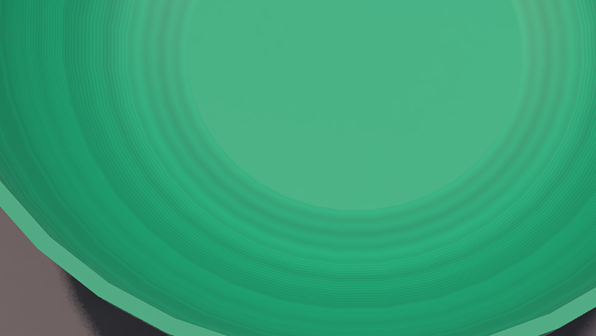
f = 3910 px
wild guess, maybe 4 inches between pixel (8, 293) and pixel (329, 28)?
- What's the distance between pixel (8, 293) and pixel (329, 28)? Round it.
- 3 inches
